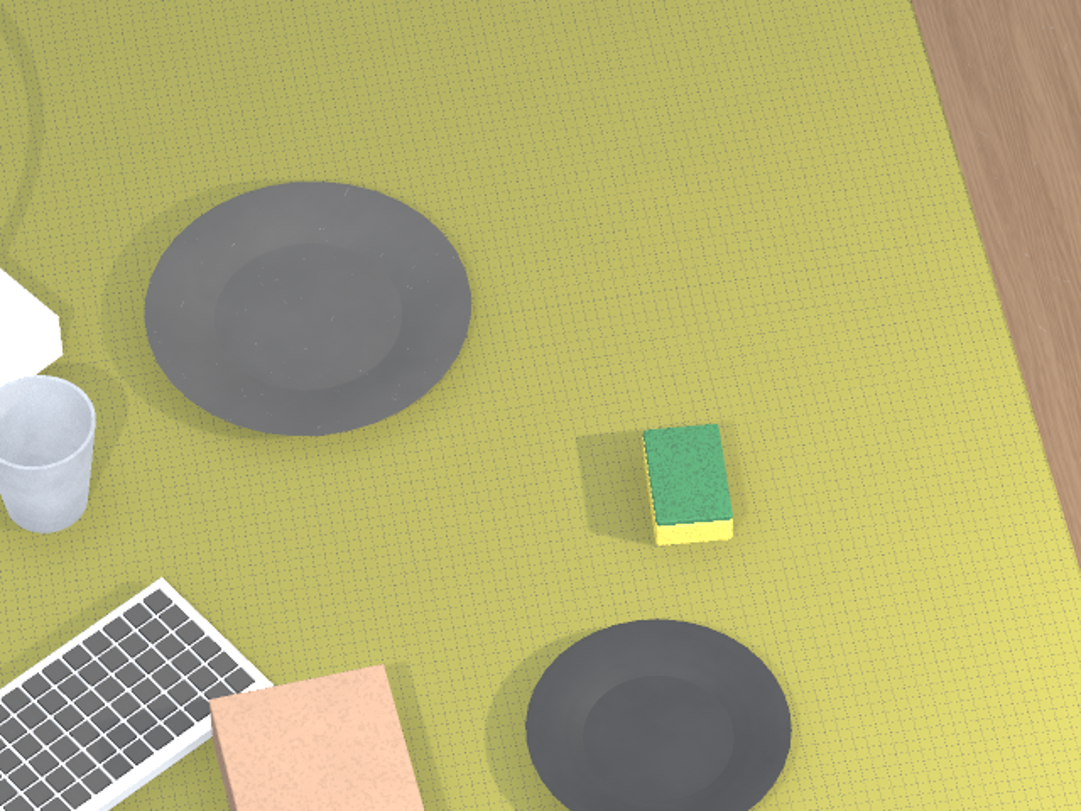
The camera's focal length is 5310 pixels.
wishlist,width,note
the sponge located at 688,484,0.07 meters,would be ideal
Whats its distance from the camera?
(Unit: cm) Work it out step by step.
Actual span ≈ 5.8 cm
Endpoints: (649, 490), (726, 478)
Apparent span = √((726 − 649)² + (490 − 478)²) = 78 px
Depth = focal length × actual span ÷ apparent span = 5310 × 5.8 ÷ 78 = 394.8 cm
